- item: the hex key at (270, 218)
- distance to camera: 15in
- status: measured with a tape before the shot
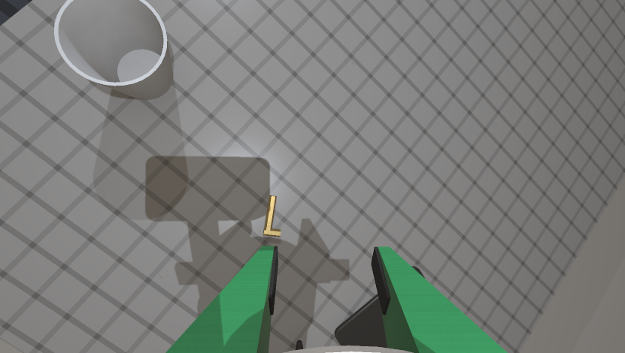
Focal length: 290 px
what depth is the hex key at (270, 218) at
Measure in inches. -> 15in
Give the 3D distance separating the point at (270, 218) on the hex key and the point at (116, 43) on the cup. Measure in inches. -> 10.6in
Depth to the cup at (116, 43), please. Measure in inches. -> 12.8in
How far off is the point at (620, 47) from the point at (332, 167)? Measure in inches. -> 24.6in
